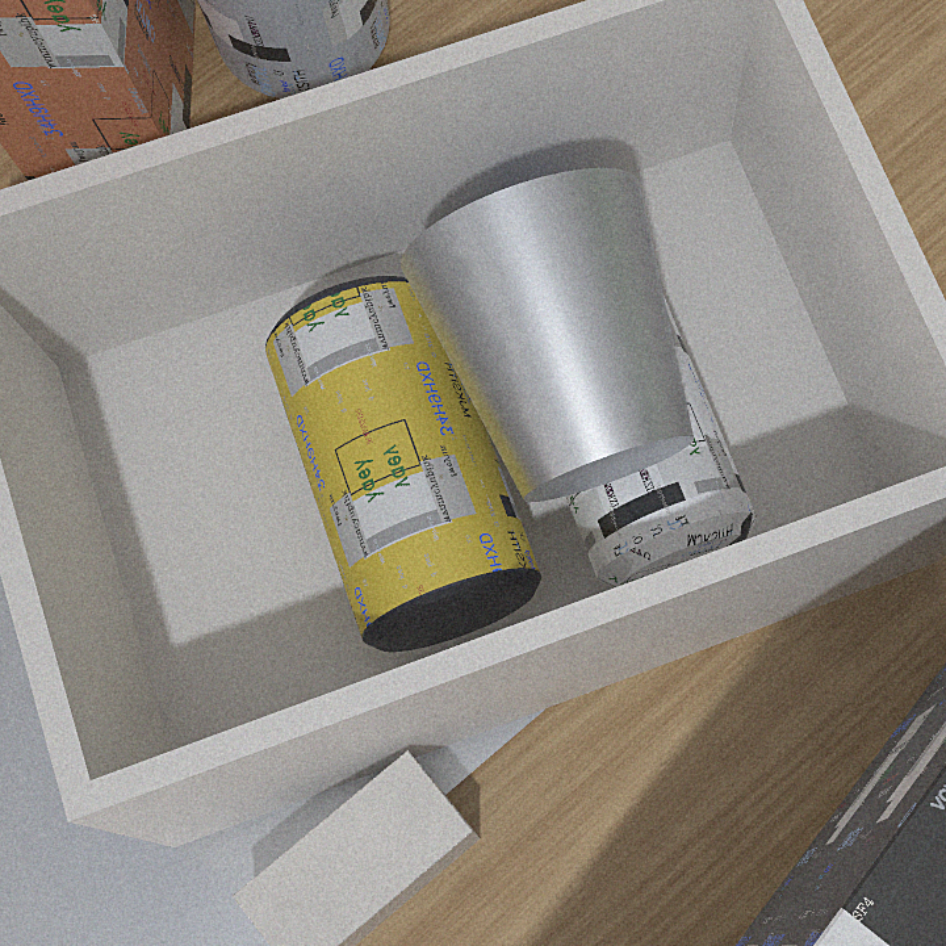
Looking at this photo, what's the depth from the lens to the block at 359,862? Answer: That's 52.2 cm.
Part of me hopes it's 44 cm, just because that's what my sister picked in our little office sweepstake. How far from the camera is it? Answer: Estimated at 52.2 cm.
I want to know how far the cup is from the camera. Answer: Looks like 47.8 cm.
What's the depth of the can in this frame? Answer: Maybe 53.1 cm.
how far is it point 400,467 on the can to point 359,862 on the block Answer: They're about 13.2 cm apart.
